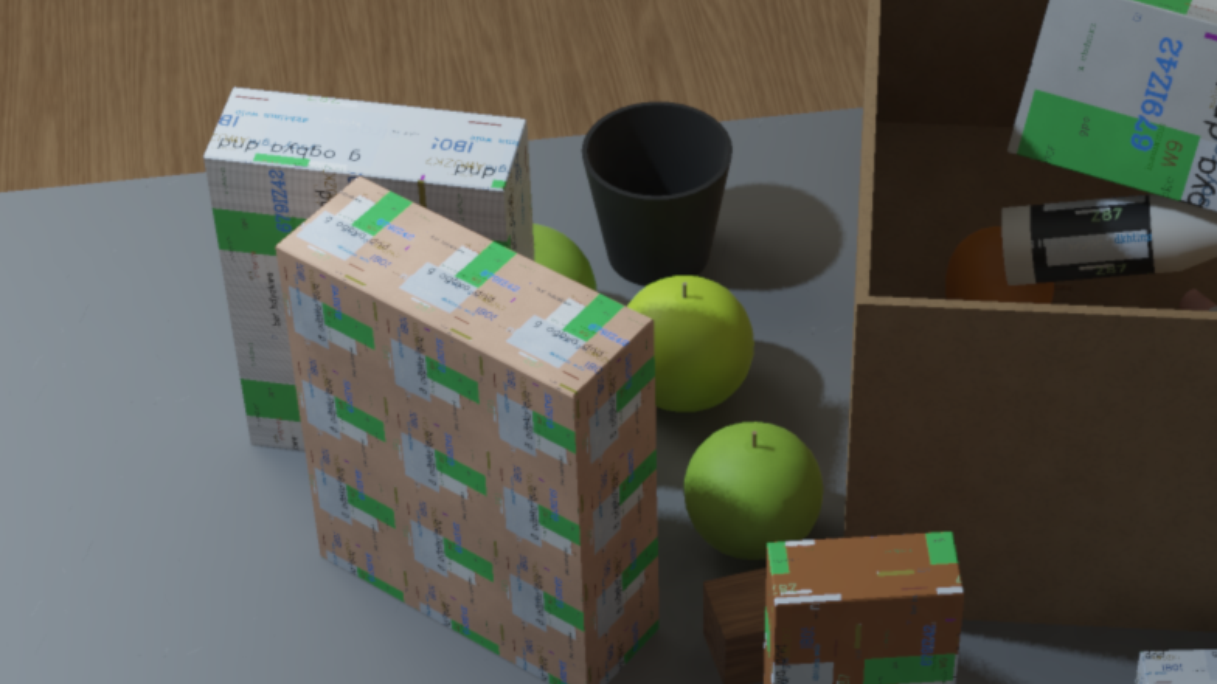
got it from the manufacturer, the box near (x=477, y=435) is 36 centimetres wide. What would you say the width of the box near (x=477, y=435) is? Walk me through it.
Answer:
Real size = 36.0 cm, as given
Answer: 36.0 cm
